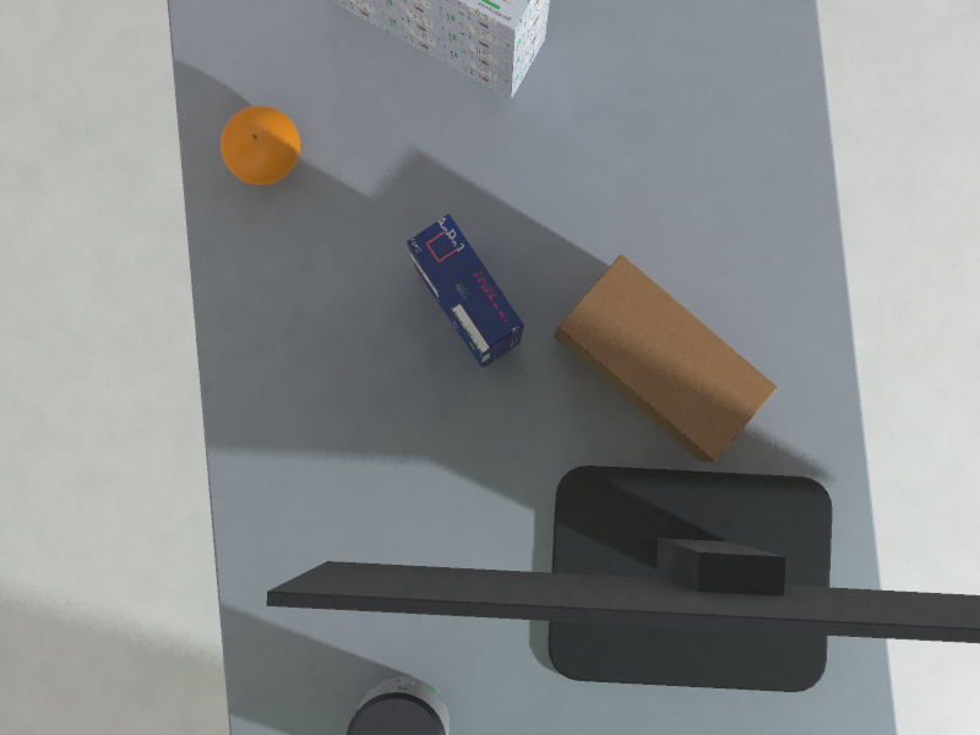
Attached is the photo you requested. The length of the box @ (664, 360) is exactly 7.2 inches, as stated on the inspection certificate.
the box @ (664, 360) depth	60.7 inches
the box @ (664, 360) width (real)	3.7 inches
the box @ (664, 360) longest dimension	7.2 inches
